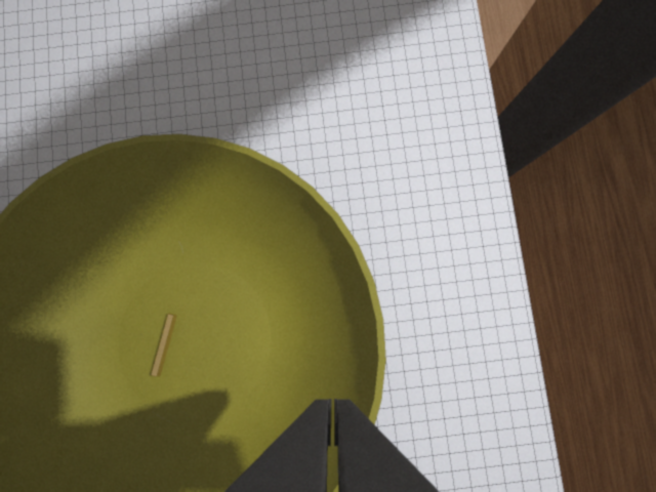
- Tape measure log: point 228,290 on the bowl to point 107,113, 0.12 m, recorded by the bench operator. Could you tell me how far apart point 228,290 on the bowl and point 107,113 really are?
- 0.12 m.
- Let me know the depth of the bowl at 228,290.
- 0.211 m.
